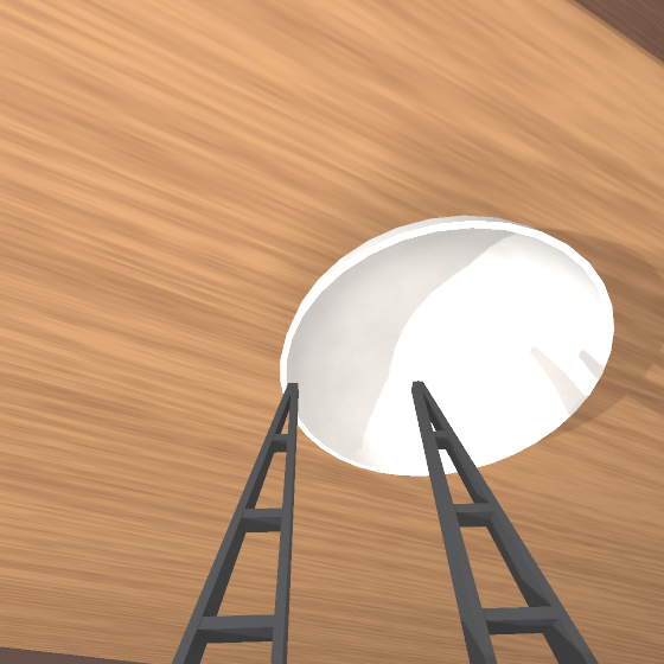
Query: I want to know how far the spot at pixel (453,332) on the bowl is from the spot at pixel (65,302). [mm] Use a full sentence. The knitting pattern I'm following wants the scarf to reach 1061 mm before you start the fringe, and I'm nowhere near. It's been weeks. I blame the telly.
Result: A straight line from the spot at pixel (453,332) on the bowl to the spot at pixel (65,302) would be 233 mm long.
